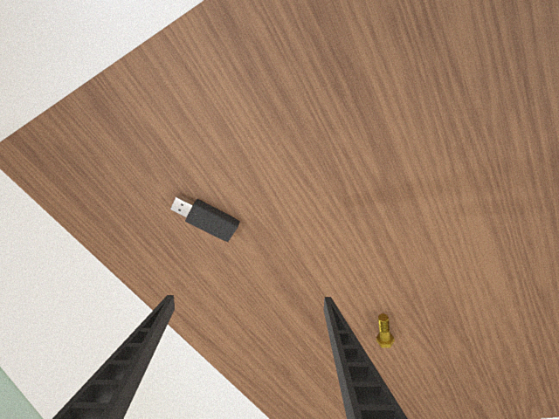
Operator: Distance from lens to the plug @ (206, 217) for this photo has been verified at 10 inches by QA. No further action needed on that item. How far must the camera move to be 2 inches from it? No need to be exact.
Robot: 8 inches.
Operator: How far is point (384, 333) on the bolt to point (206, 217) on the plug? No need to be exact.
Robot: 7 inches.
